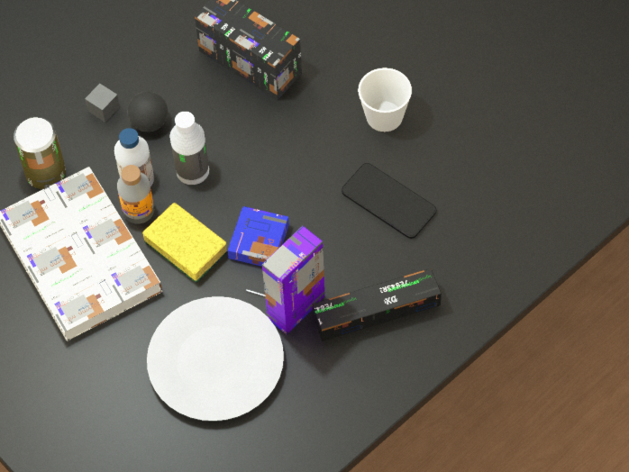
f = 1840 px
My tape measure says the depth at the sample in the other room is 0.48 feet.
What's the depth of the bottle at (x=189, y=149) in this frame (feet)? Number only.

9.4

